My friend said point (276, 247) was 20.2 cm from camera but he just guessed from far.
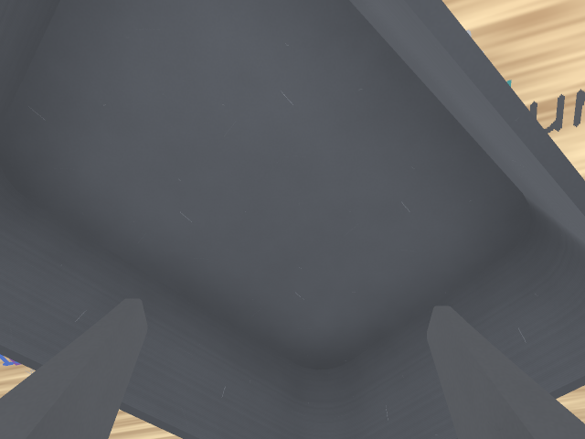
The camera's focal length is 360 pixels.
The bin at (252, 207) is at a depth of 17.2 cm.
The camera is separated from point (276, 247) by 18.4 cm.
